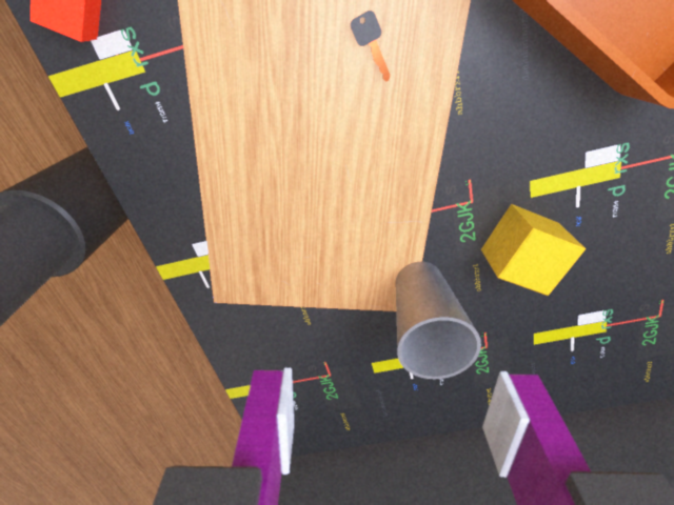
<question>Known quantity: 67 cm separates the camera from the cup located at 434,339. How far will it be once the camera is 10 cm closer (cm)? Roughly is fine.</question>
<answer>57 cm.</answer>
